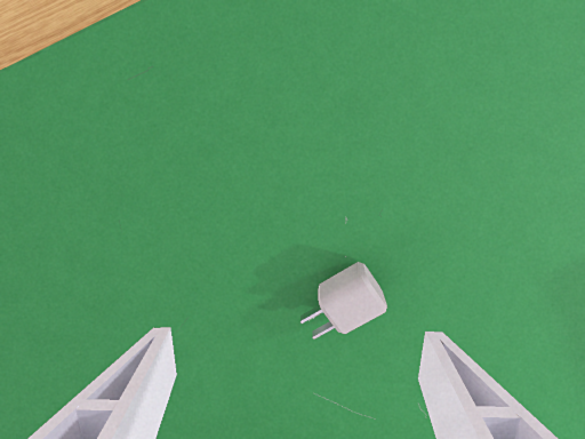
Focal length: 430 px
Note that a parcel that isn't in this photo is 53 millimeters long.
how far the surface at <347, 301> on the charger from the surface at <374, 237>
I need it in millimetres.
Roughly 42 millimeters.
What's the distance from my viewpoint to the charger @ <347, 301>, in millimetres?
Roughly 235 millimeters.
